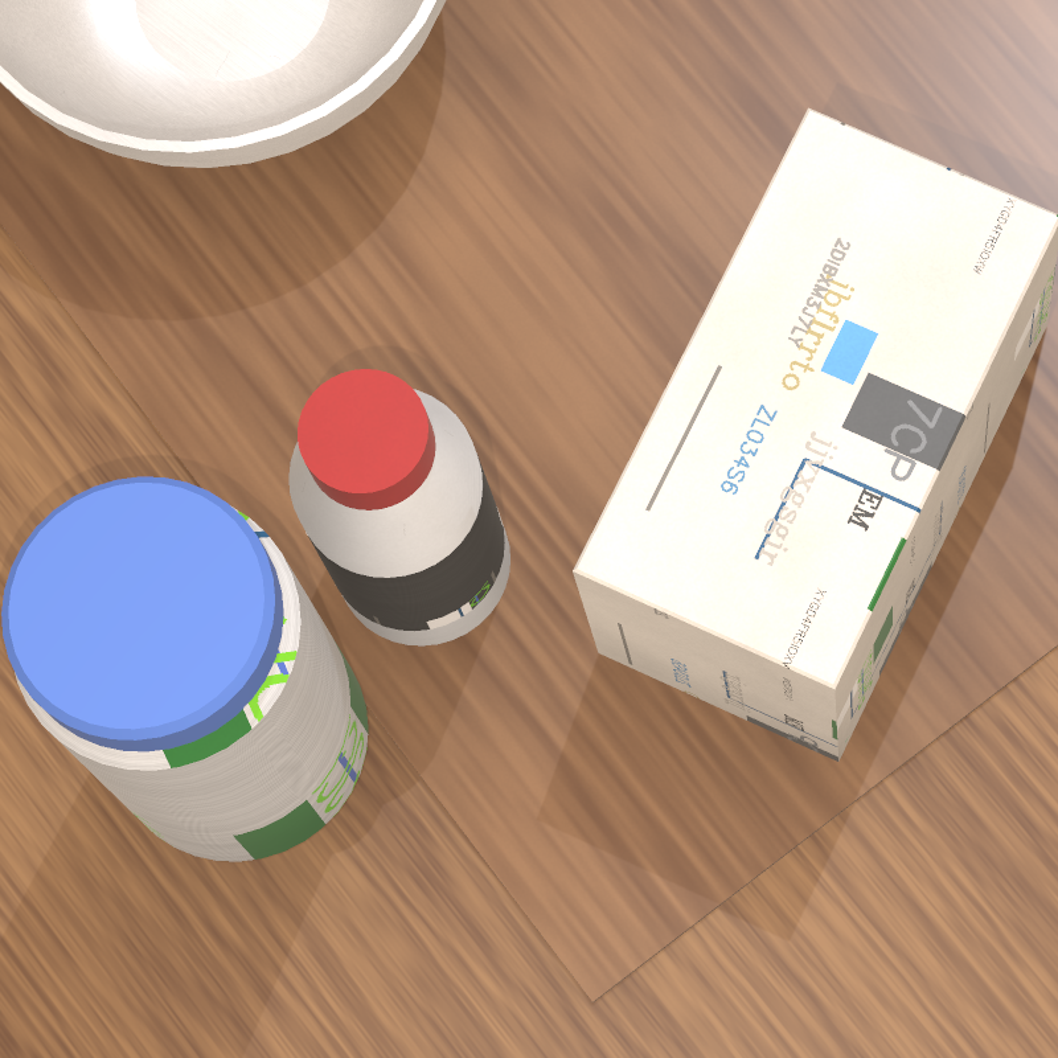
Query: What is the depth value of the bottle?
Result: 77.6 centimeters
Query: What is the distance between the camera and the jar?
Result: 72.5 centimeters
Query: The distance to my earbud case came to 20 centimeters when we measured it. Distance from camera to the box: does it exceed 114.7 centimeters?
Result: no
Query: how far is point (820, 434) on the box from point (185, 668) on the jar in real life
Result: 16.2 centimeters
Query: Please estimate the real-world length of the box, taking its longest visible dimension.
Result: 14.6 centimeters
